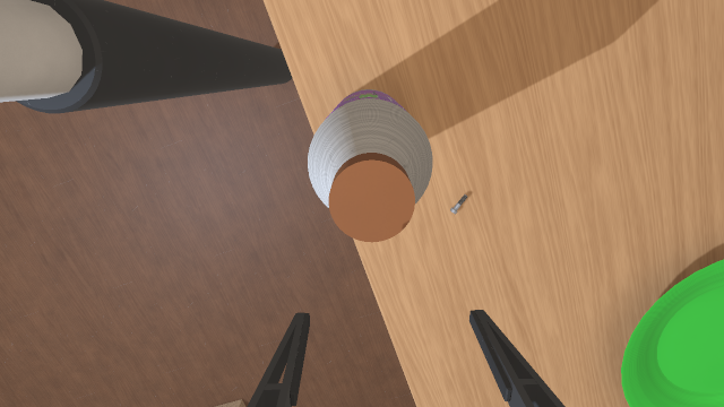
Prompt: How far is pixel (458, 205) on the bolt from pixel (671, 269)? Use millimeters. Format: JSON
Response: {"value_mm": 207}

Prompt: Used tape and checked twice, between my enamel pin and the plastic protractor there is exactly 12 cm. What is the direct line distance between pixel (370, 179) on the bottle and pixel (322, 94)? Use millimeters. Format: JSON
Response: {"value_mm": 193}

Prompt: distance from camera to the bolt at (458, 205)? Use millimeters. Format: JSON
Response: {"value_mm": 329}

